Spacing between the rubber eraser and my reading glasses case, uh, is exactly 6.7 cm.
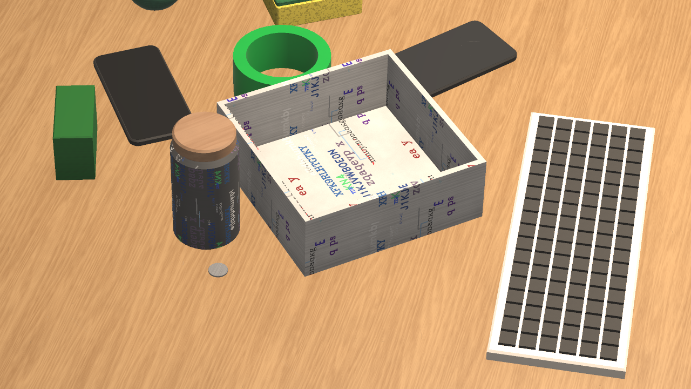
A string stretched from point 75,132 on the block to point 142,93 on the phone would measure 15 cm.
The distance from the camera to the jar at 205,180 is 219 cm.
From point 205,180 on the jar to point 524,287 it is 32 cm.
